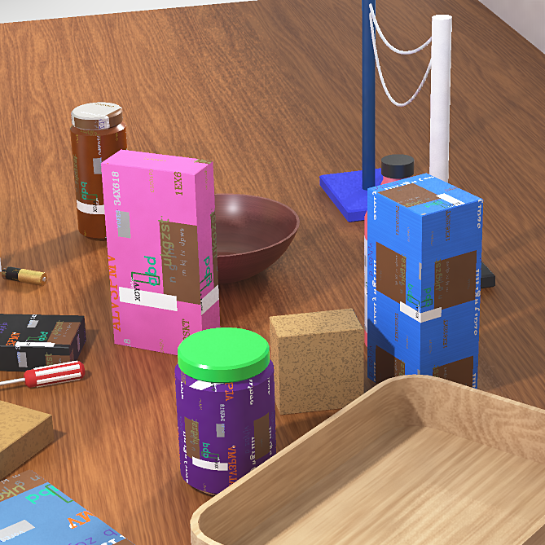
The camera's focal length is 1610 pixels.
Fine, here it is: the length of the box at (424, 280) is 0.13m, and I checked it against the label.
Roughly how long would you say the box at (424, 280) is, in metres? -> 0.13m.
